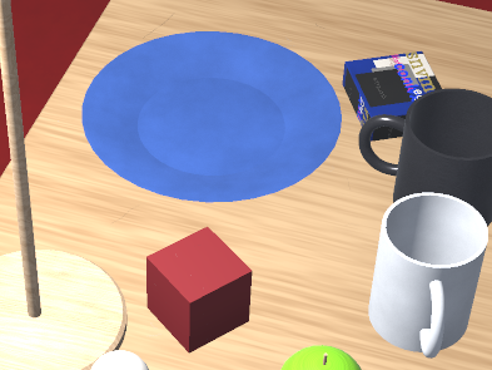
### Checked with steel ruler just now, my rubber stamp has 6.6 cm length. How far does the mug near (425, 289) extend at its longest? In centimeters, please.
Maybe 12 cm.

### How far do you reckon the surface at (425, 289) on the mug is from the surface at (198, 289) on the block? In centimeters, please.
approx 16.7 cm

